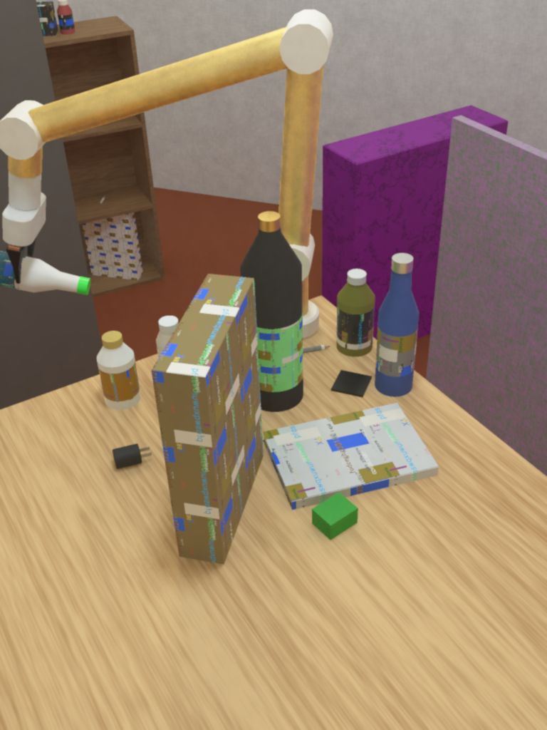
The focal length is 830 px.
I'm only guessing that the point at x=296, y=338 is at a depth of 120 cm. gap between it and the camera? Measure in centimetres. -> About 121.6 cm from the camera.
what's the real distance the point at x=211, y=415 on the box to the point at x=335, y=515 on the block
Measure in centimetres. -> Estimated: 26 cm.
